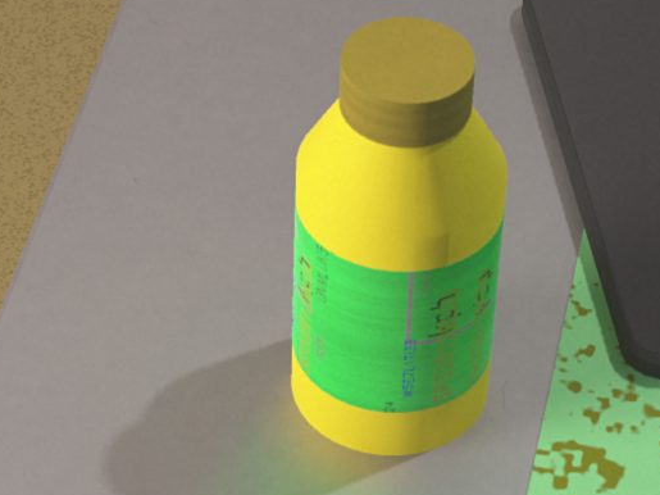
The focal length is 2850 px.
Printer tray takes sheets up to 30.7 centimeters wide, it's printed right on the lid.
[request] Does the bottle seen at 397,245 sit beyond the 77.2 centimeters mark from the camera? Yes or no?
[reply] no
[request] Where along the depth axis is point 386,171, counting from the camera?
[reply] roughly 63.2 centimeters
